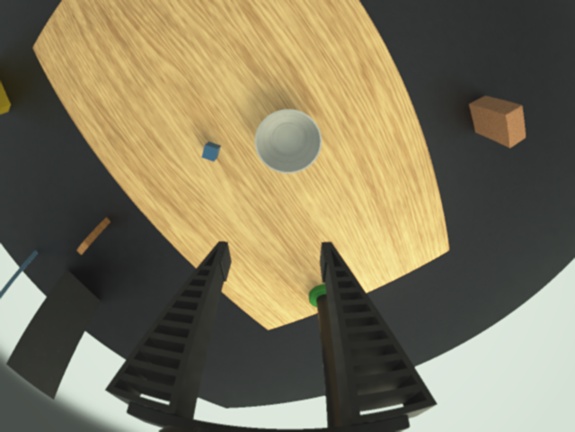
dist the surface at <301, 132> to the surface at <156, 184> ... 32.9cm
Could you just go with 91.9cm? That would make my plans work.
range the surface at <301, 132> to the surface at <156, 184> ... 32.9cm
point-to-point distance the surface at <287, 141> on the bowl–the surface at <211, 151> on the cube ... 14.3cm
